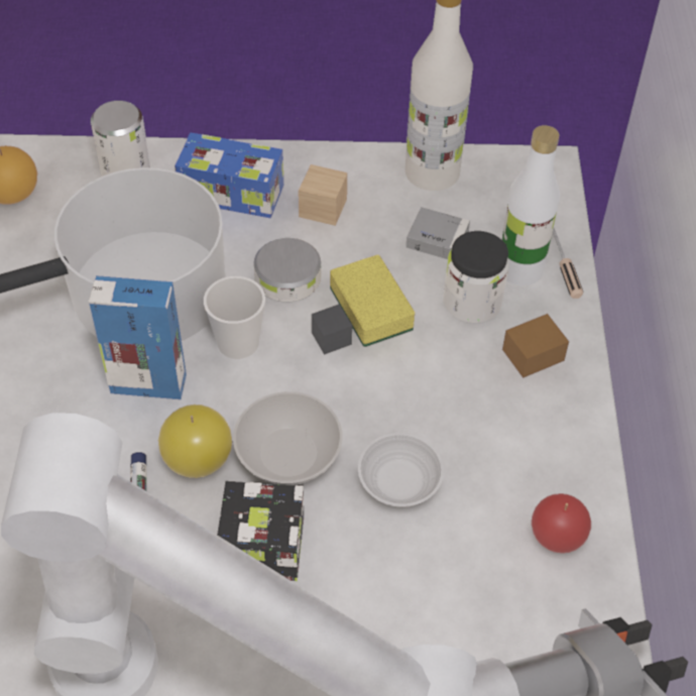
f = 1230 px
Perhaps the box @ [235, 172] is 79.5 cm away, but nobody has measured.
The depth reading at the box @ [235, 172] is 158.4 cm.
